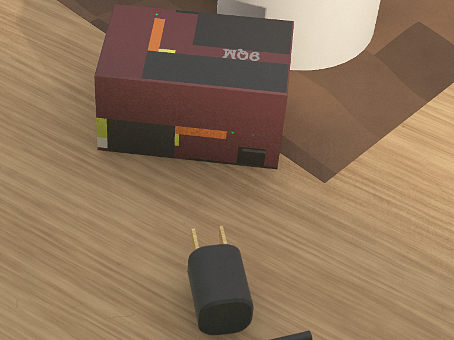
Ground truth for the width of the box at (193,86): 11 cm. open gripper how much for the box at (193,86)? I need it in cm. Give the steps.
True span ≈ 11.0 cm (as stated)
So the width is 11.0 cm.
